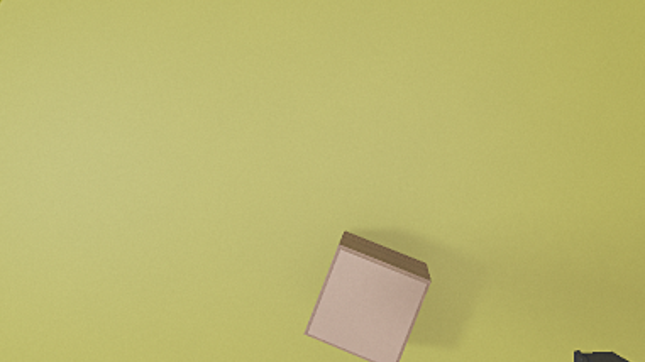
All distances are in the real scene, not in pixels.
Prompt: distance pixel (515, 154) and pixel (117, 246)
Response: Approximately 13.3 cm.

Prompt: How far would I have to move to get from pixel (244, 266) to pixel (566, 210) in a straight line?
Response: Straight line: 10.4 cm.

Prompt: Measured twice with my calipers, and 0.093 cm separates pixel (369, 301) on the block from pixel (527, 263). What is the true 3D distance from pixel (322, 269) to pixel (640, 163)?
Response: They're about 10.5 cm apart.

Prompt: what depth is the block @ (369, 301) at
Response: It's roughly 20.1 cm from the lens.

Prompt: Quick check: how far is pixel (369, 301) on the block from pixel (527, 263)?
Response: About 5.7 cm, going by the photo. Is 0.093 cm a typo?

